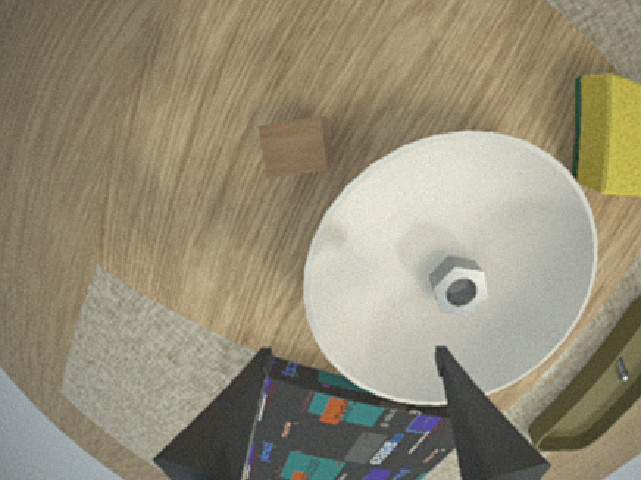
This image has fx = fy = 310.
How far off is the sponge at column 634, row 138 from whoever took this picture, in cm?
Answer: 10.7
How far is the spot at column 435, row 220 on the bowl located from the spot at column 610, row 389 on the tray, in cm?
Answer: 31.9
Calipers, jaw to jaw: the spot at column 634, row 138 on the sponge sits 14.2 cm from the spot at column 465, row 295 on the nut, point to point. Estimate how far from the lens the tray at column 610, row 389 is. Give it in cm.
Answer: 20
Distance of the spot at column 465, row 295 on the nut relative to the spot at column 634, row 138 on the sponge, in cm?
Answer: 14.2
